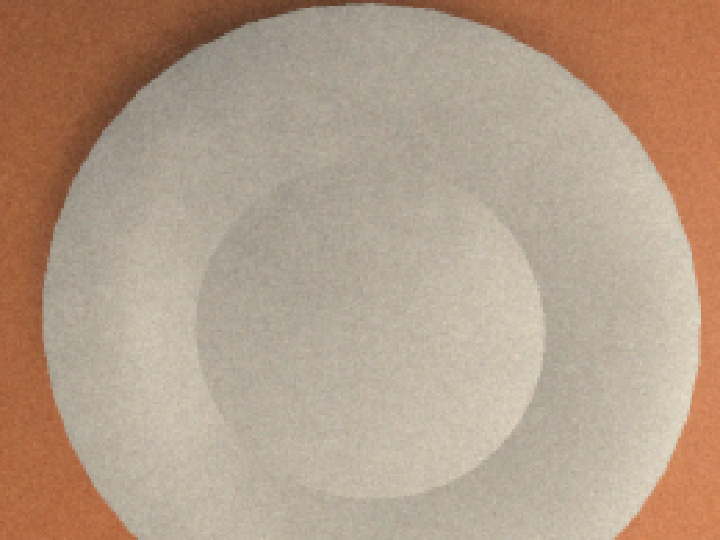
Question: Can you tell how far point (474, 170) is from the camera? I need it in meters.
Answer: 0.196 m

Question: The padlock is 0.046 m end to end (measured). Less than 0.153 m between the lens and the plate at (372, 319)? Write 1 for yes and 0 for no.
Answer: 0

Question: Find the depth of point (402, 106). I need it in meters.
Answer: 0.191 m

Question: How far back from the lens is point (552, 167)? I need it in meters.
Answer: 0.189 m

